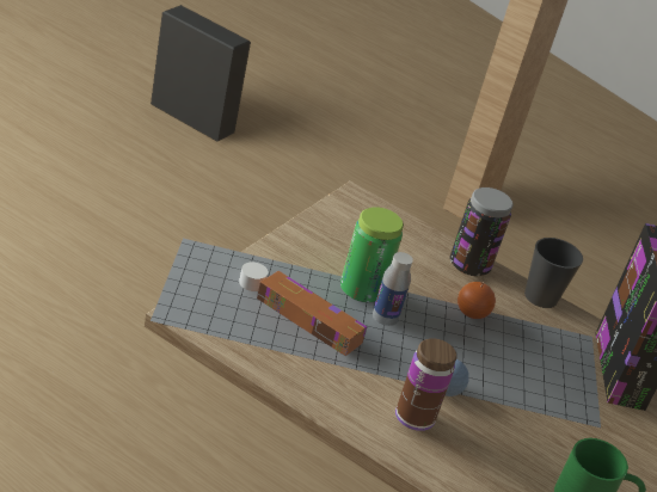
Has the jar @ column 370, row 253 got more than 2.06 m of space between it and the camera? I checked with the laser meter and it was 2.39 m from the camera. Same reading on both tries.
Yes
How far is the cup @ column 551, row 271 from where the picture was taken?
2.53 m
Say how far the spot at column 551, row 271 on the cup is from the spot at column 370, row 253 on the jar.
0.42 m
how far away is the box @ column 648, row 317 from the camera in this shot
2.25 m
